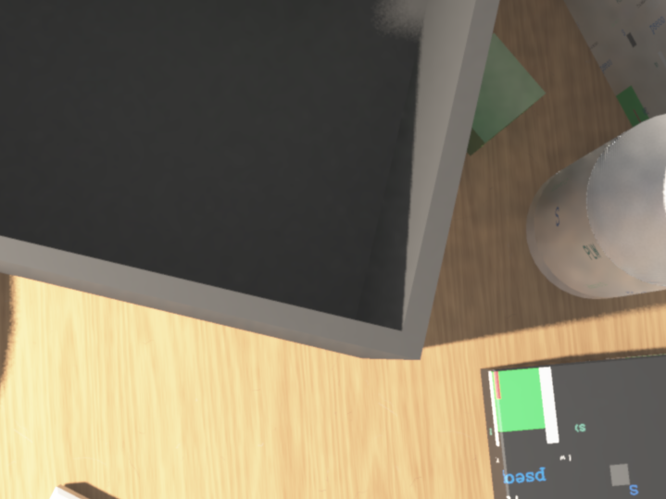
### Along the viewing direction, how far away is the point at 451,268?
20in

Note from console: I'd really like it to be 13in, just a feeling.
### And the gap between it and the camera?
20in

